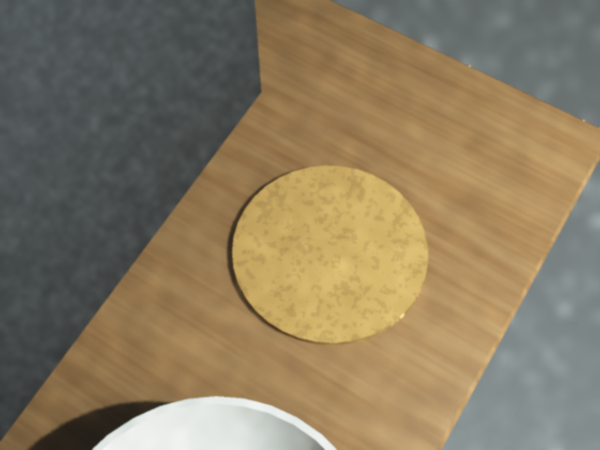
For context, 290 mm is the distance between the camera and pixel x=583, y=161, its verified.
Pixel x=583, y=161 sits 290 mm from the camera.
